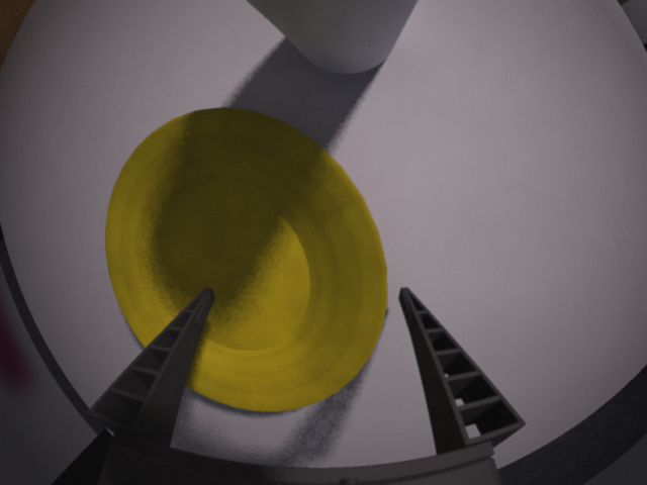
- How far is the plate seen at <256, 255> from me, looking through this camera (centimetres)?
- approx. 15.8 cm
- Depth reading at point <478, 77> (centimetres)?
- approx. 11.6 cm
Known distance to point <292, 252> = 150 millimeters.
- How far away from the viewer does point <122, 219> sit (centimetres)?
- approx. 15.1 cm
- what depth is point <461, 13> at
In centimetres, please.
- approx. 10.4 cm
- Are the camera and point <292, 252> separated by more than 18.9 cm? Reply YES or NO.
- NO
